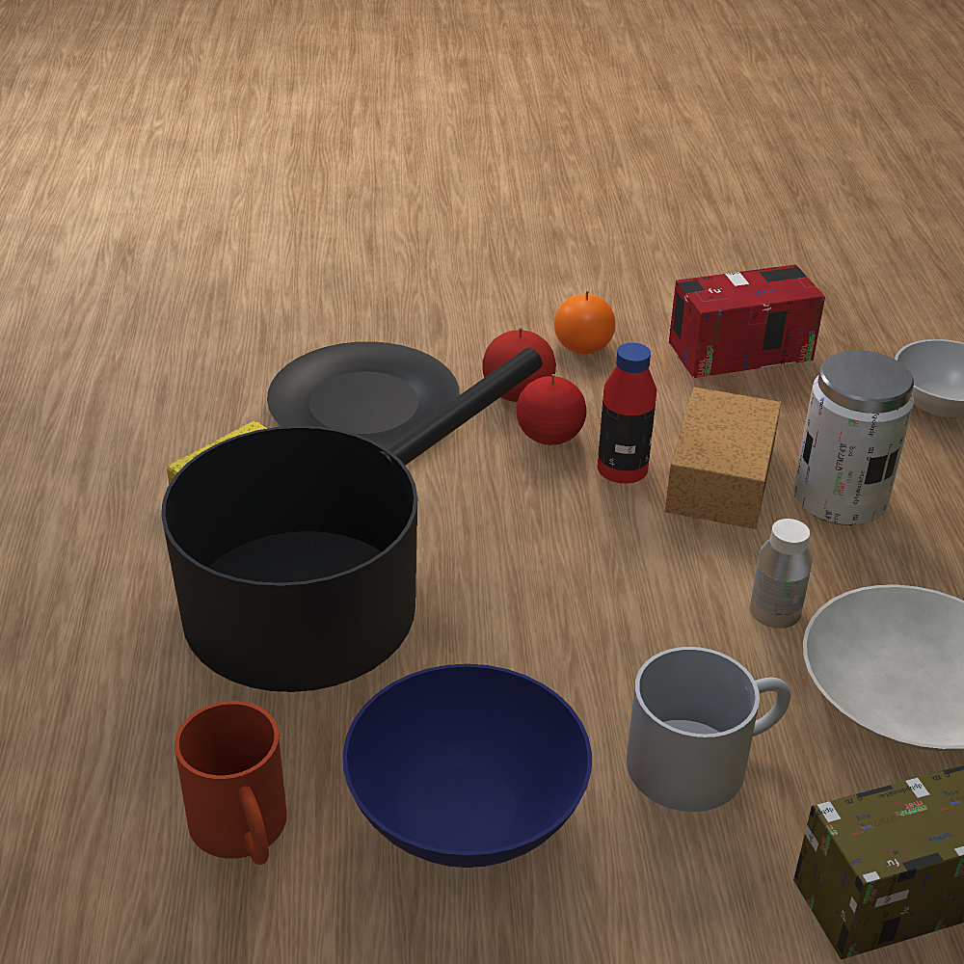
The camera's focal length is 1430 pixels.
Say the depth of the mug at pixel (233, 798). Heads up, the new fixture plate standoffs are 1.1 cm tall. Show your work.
Physical size ≈ 6.8 cm
Opposite edges: (181, 789), (282, 778)
Apparent size = sqrt((282 - 181)^2 + (789 - 778)^2) = 102 px
Depth = focal length * physical size / apparent size = 1430 * 6.8 / 102 = 95.3 cm
